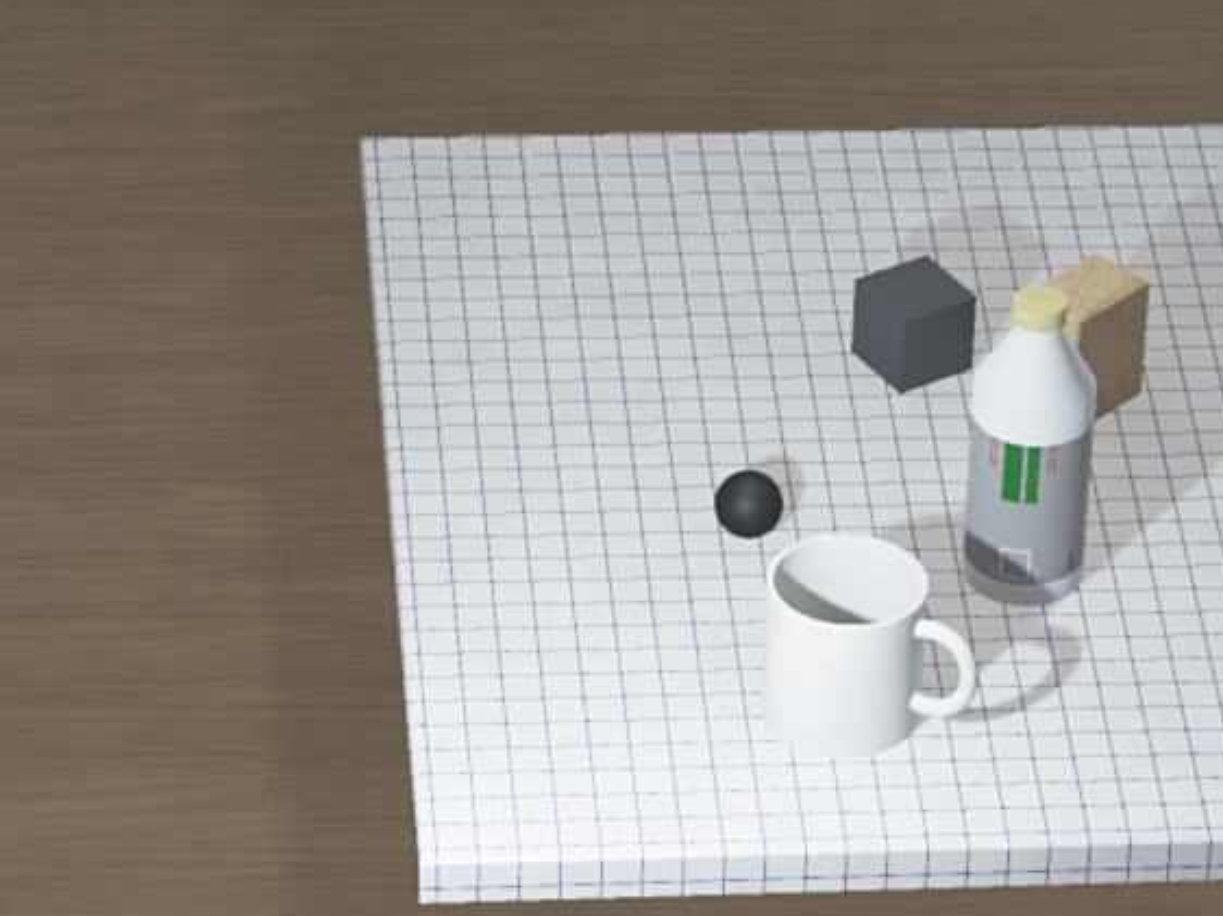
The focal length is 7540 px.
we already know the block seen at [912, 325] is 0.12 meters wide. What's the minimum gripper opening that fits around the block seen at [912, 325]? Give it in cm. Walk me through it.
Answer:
Real size = 12.0 cm, as given
There's nothing to calculate: the width is 12.0 cm.
